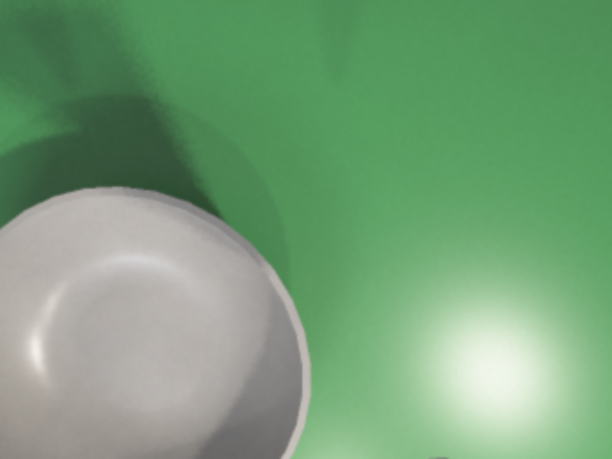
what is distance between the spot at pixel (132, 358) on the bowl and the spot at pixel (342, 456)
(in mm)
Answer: About 108 mm
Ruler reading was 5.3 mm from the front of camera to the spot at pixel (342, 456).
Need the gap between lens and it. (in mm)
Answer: 5.3 mm can't be right. It looks like about 262 mm.
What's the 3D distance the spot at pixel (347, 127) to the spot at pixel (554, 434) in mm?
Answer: About 181 mm
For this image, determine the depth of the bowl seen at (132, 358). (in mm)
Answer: About 246 mm
